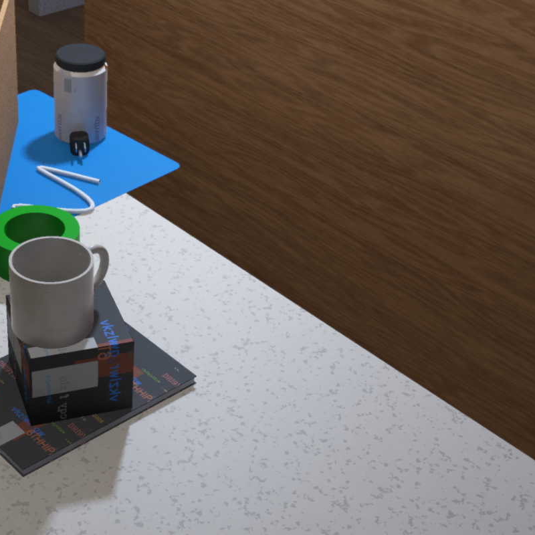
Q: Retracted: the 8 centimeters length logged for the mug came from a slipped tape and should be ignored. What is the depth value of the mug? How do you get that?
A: True size ≈ 11.5 cm
Opposite edges: (58, 237), (58, 348)
Size in the image = 348 - 237 = 111 px
Focal length ≈ 1140 px
Distance from the camera = focal length * true size / size in the image = 1140 * 11.5 / 111 = 118.1 cm
